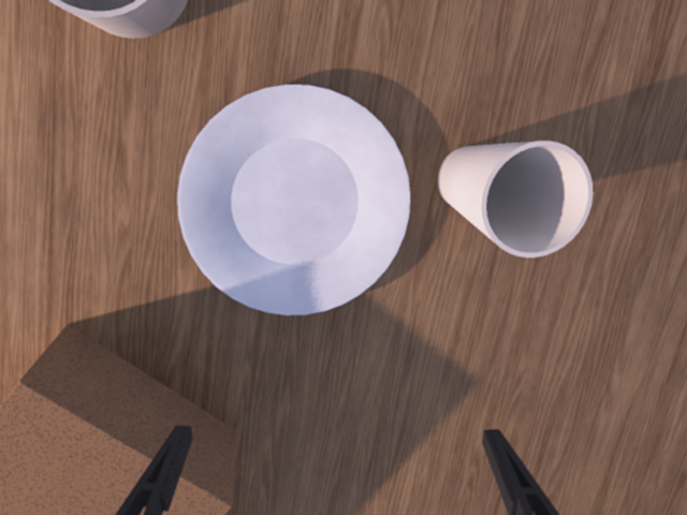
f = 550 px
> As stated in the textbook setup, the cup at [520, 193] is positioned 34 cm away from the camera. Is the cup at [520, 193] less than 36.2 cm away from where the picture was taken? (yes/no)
yes
